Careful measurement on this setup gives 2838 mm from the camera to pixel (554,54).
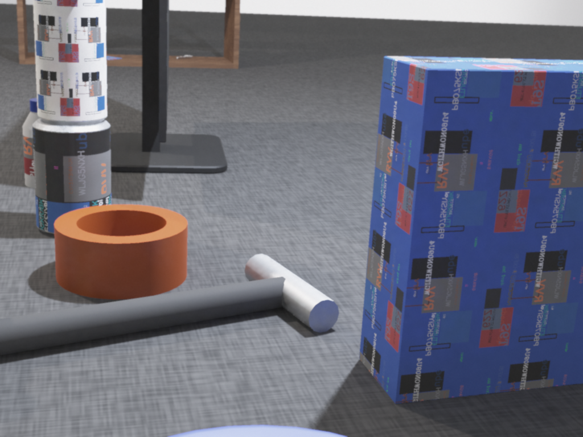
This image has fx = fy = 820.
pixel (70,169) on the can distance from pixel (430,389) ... 372 mm
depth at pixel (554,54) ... 2838 mm
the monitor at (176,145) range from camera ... 1044 mm
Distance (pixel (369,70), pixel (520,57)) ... 819 mm
